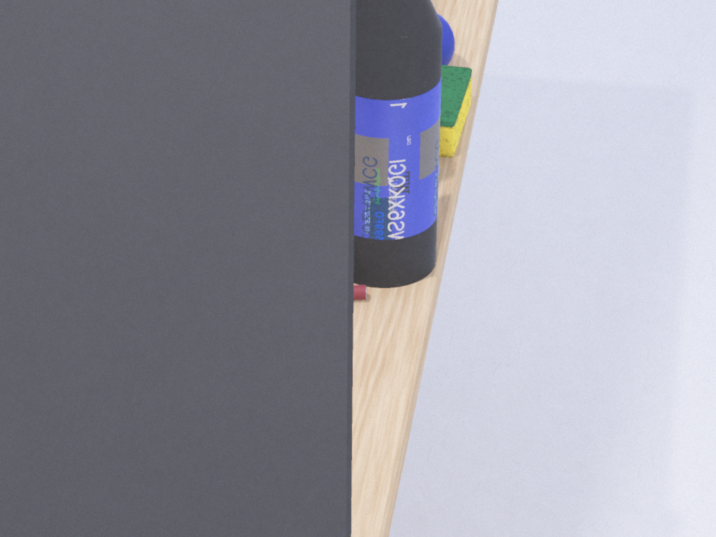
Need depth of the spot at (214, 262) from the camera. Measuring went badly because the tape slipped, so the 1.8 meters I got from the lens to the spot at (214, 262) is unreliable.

1.26 meters

